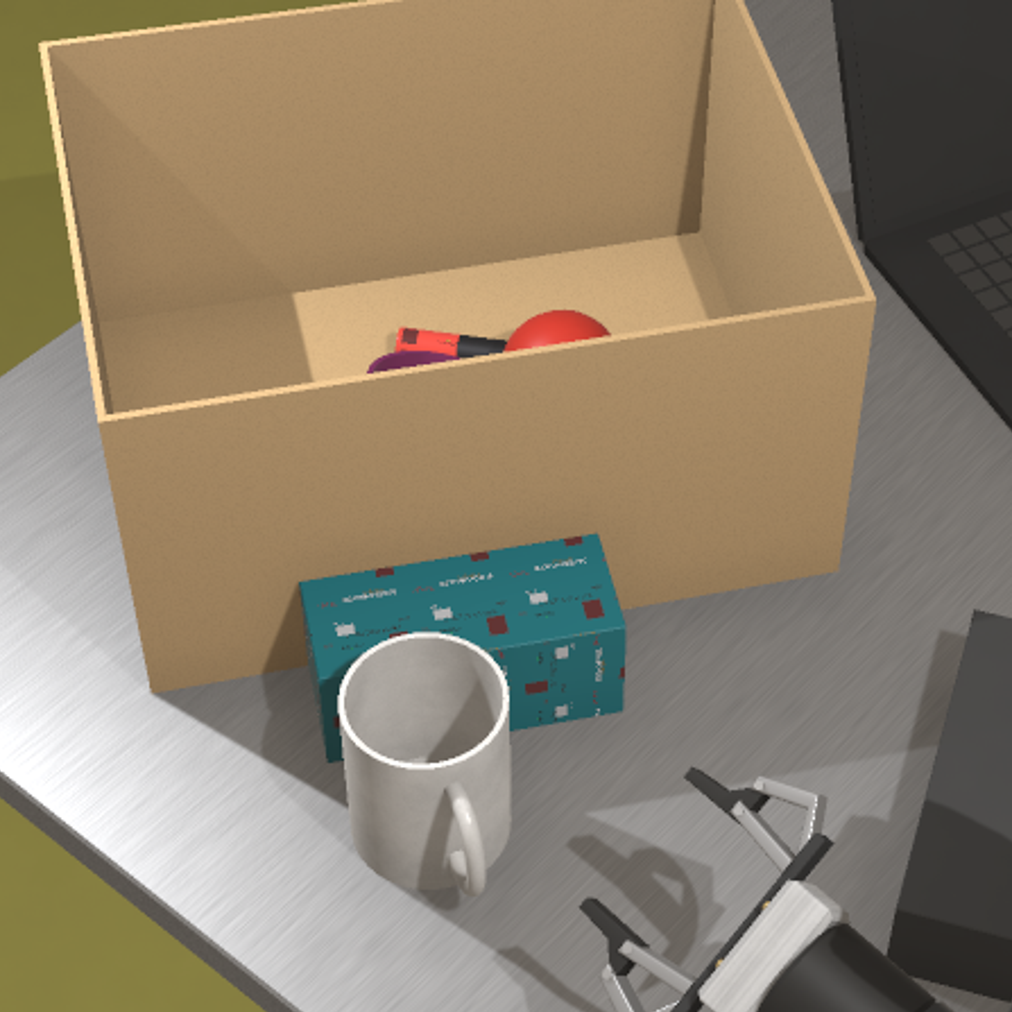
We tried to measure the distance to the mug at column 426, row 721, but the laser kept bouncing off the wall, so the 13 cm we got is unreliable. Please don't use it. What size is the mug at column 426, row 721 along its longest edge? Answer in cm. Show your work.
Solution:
Distance from the camera ~ 129.9 cm
Opposite edges: (421, 632), (428, 888)
Apparent size = sqrt((428 - 421)**2 + (888 - 632)**2) = 256 px
Focal length ~ 2510 px
True size = distance from the camera * apparent size / focal length = 129.9 * 256 / 2510 = 13.2 cm
